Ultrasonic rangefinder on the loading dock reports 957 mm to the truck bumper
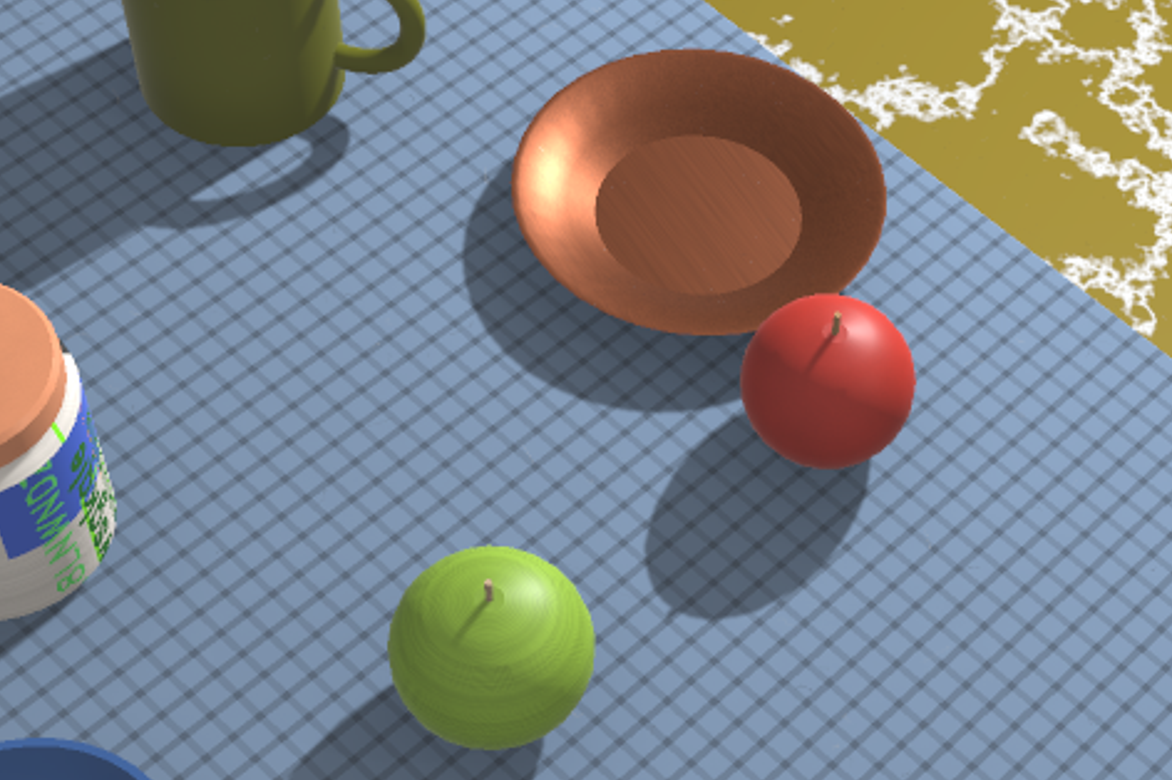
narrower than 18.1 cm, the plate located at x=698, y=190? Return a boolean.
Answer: true
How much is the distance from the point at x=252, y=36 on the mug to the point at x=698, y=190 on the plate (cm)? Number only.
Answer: 17.9
